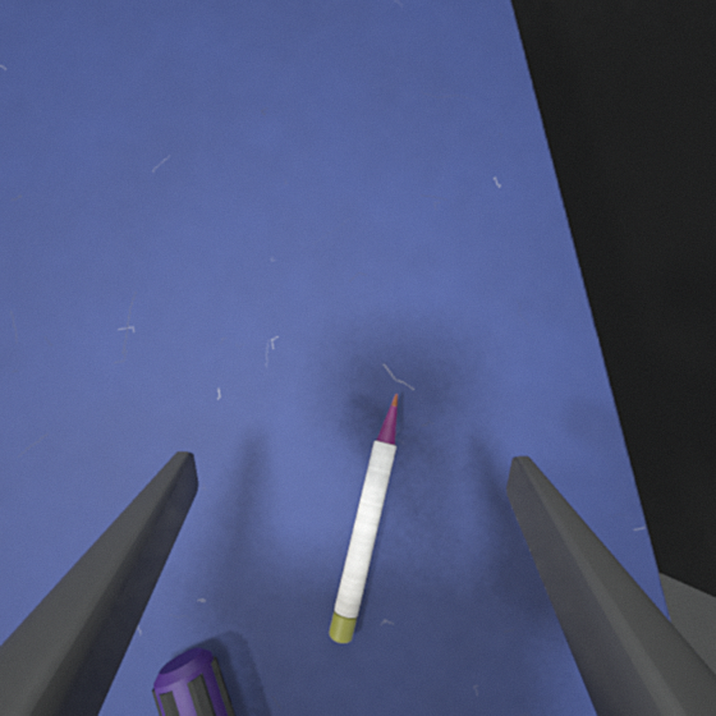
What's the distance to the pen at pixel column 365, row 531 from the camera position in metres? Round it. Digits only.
0.19
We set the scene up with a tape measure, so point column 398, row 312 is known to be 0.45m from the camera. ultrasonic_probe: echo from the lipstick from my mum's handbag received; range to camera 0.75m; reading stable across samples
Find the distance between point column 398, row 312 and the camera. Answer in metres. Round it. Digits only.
0.45
